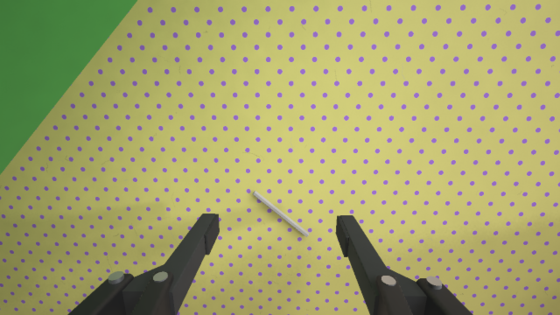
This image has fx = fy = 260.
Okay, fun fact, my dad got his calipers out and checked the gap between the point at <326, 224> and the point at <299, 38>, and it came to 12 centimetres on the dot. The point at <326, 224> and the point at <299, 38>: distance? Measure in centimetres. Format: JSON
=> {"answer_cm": 12}
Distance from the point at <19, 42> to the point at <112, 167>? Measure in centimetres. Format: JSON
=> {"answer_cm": 8.2}
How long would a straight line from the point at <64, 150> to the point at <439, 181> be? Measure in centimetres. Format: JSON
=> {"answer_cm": 24.6}
